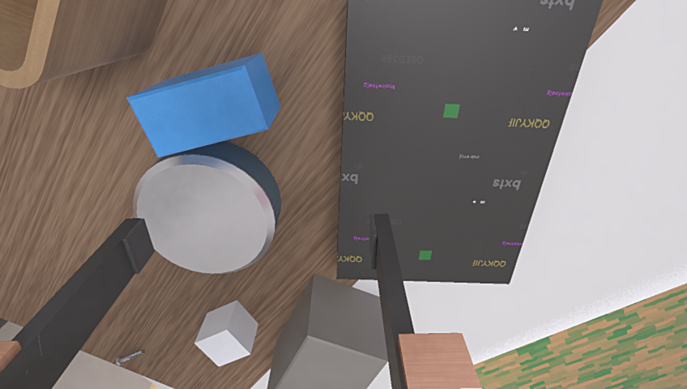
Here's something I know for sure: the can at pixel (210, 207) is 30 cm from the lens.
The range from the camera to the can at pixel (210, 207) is 30 cm.
